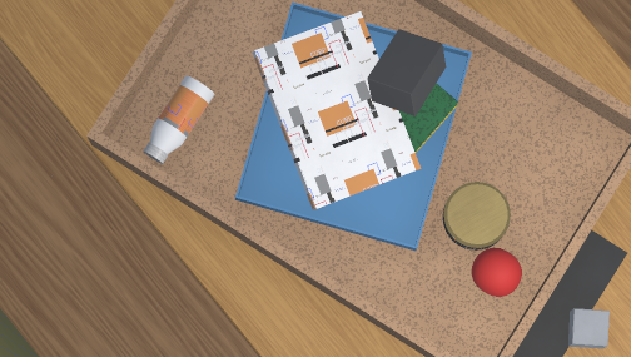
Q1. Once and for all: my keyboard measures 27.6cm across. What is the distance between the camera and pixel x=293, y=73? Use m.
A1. 2.83 meters

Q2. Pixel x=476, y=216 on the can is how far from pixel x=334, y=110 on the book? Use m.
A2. 0.23 meters

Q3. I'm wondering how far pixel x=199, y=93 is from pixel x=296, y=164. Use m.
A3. 0.16 meters

